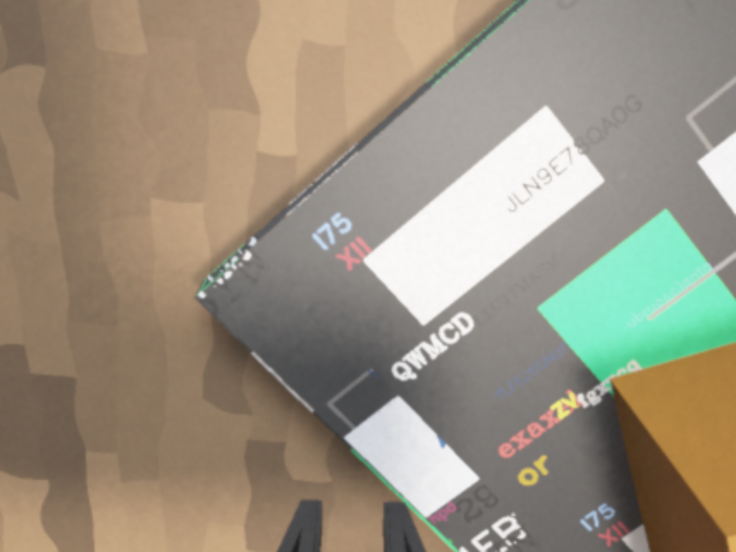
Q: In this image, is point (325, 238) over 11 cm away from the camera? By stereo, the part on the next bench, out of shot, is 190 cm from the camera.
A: yes
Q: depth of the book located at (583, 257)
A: 16 cm
